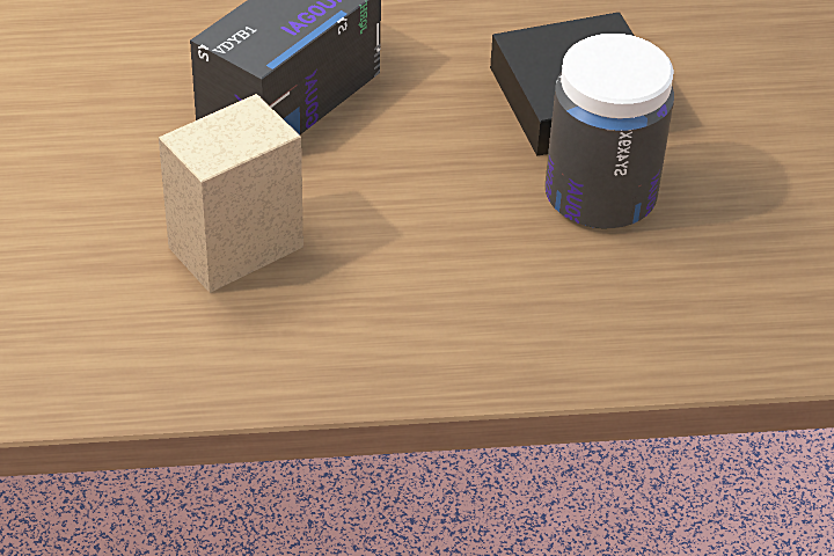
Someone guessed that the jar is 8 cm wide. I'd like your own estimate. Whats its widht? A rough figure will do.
7 cm
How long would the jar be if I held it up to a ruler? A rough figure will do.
12 cm
